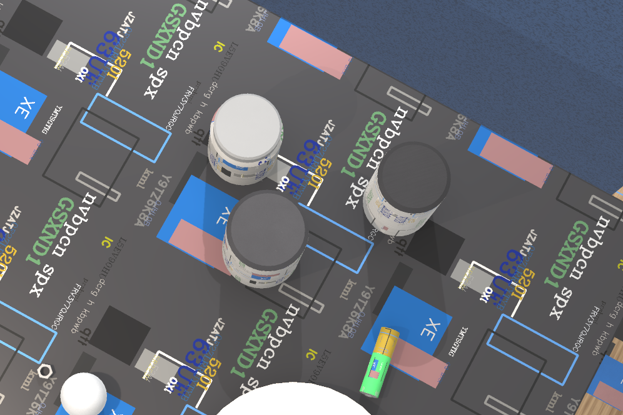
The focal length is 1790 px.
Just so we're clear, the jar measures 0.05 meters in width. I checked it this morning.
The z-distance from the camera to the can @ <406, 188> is 1.23 meters.
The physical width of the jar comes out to 0.05 meters.
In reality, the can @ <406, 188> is 0.05 meters wide.
